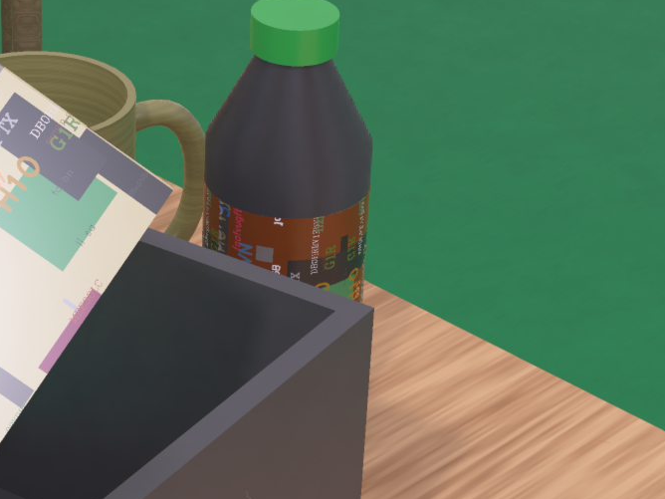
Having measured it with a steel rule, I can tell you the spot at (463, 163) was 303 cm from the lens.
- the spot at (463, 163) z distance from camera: 303 cm
